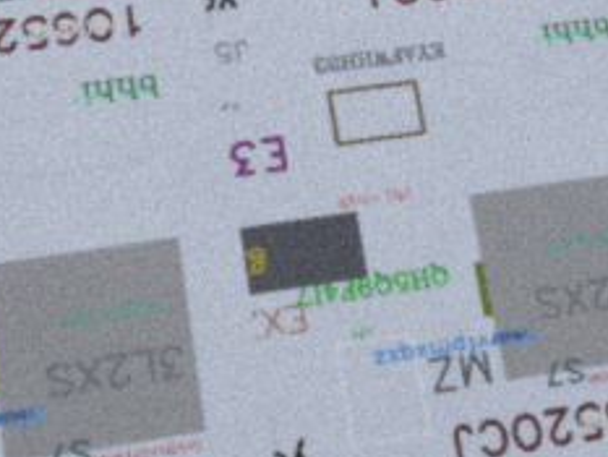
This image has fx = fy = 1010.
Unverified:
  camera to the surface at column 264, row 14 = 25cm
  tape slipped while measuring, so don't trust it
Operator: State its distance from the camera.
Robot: approx. 20.8cm
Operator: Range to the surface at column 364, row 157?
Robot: approx. 20cm
